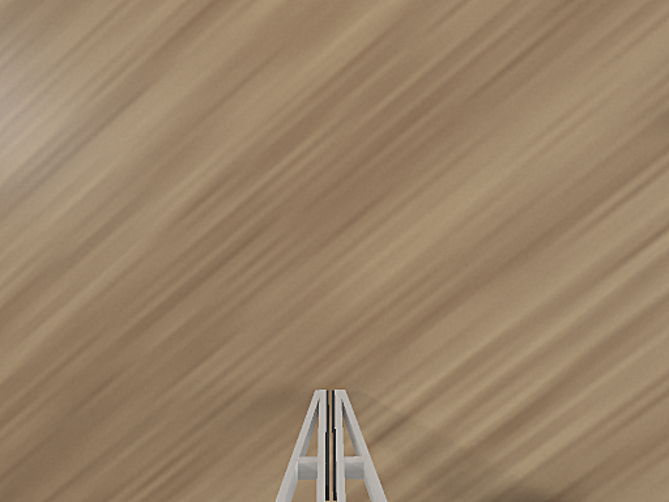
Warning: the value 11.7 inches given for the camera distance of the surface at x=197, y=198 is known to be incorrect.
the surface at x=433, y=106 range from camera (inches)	5.5
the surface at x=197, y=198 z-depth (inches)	5.8
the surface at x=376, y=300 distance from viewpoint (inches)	5.6
